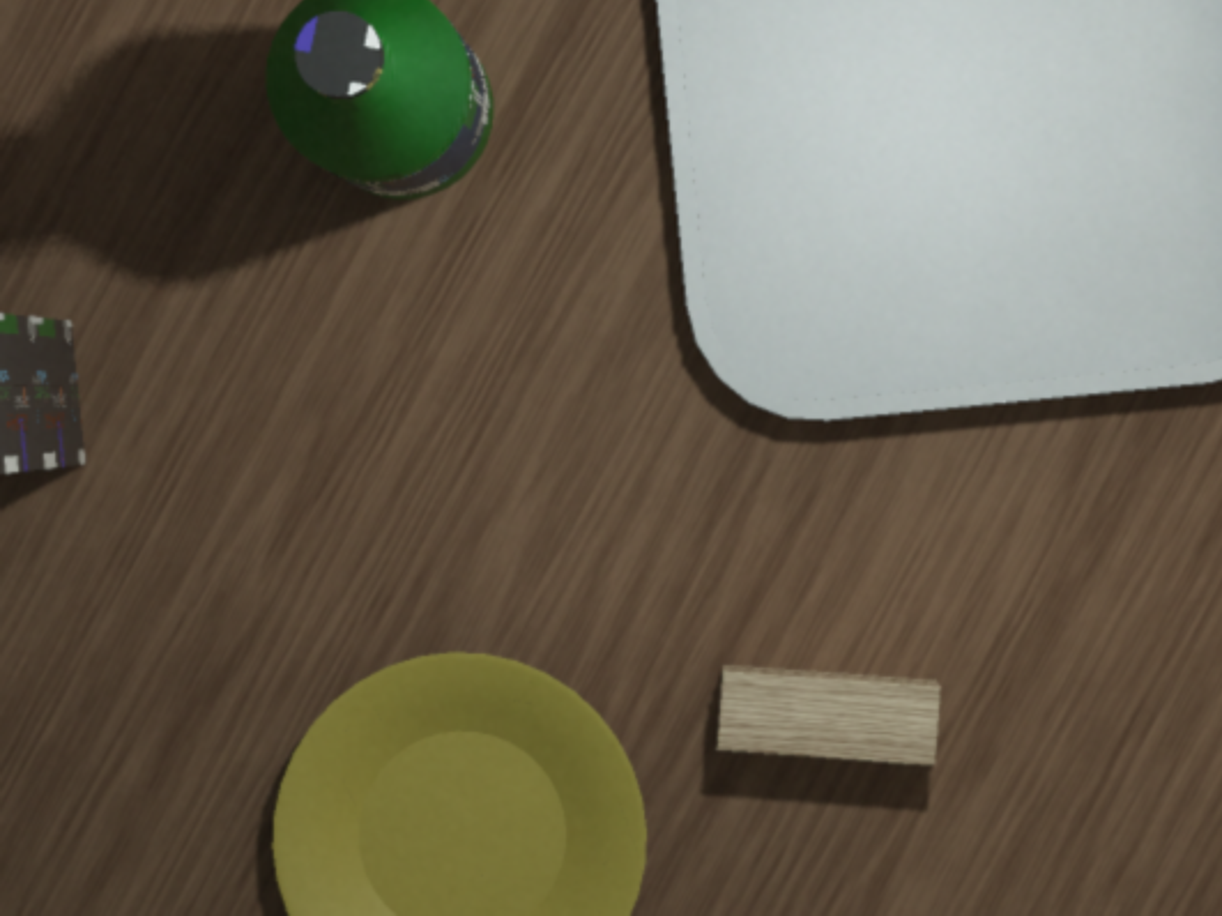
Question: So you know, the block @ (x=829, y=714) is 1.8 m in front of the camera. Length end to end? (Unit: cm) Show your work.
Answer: Distance from the camera = 180.0 cm, as given
Opposite edges: (722, 707), (938, 723)
Span in pixels = √((938 - 722)² + (723 - 707)²) = 217 px
Focal length ≈ 4310 px
Actual span = distance from the camera × span in pixels / focal length = 180.0 × 217 / 4310 = 9.1 cm
